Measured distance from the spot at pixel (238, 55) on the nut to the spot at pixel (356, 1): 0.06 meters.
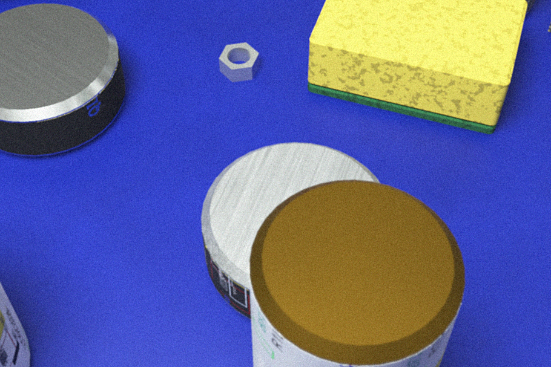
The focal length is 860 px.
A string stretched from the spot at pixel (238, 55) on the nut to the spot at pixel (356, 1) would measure 0.06 meters.
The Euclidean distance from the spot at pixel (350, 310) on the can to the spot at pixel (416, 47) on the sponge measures 0.18 meters.
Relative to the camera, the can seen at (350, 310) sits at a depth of 0.2 meters.
